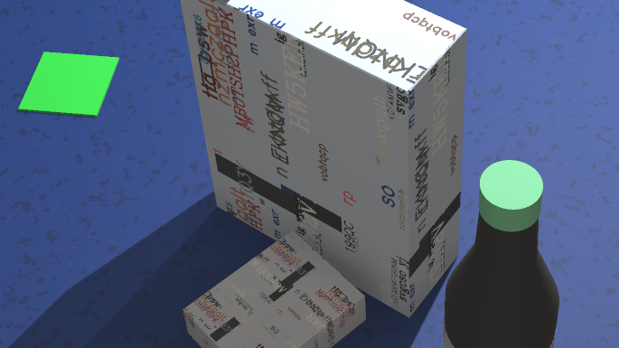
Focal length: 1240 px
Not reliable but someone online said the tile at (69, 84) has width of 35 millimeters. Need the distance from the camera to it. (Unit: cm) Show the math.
True size ~ 6.1 cm
Edges: (31, 81), (108, 87)
Apparent size = sqrt((108 - 31)**2 + (87 - 81)**2) = 77 px
Depth = focal length * true size / apparent size = 1240 * 6.1 / 77 = 98.2 cm
